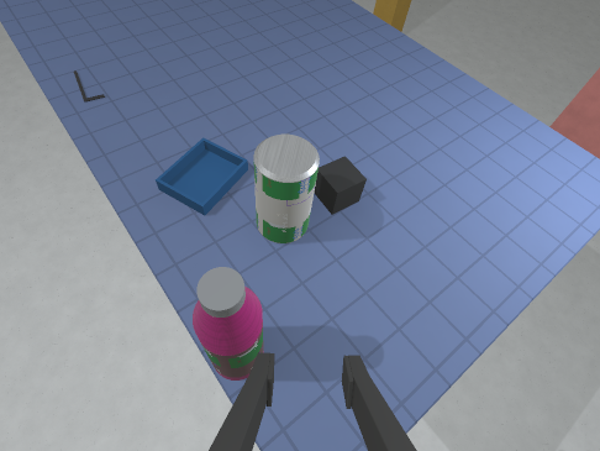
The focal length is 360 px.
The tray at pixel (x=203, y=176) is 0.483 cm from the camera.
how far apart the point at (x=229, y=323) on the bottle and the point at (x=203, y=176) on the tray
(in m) 0.291 meters
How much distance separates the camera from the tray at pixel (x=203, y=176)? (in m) That 0.483 cm doesn't fit this picture. I'd estimate 0.483 meters.
